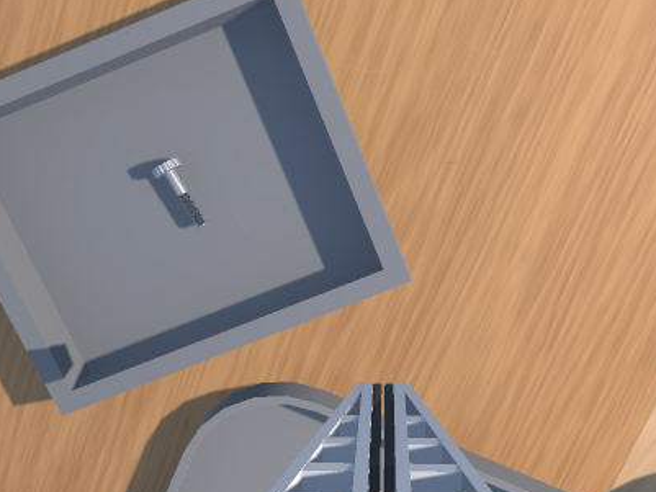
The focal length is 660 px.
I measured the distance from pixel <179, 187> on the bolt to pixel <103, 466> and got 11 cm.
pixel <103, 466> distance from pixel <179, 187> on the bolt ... 11 cm.
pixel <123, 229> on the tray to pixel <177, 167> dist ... 2.9 cm.
